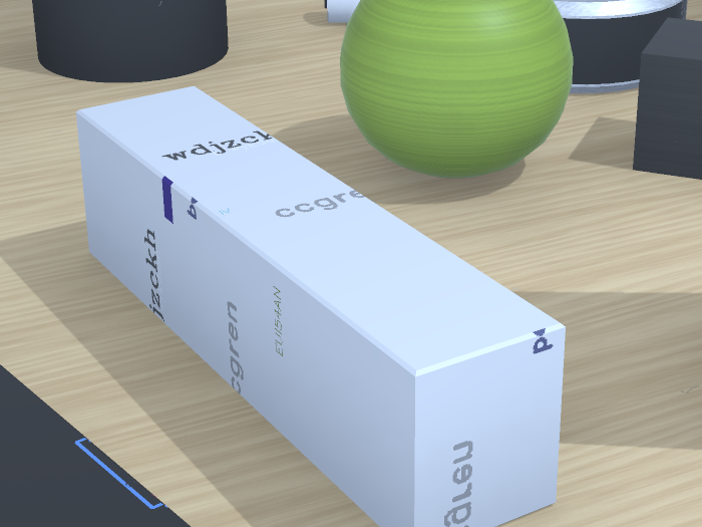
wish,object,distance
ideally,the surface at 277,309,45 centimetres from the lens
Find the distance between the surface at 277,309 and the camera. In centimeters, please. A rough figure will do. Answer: 35 centimetres
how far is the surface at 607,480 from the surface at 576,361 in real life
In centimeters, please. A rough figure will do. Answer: 5 centimetres
